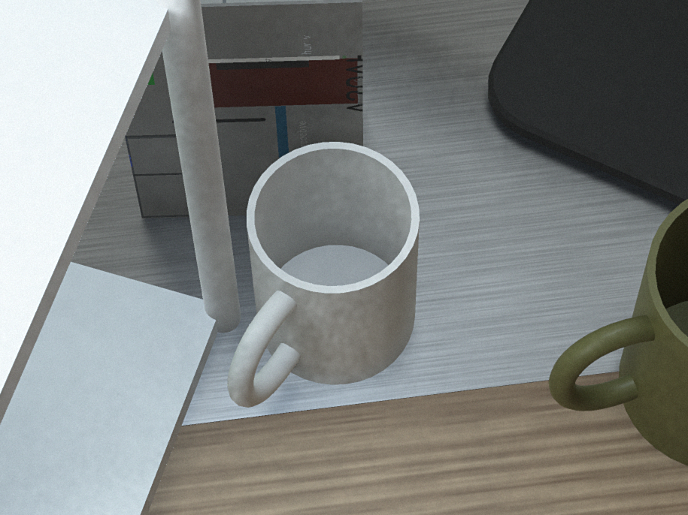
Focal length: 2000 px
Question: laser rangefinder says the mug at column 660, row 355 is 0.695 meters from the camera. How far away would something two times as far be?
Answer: 1.39 meters

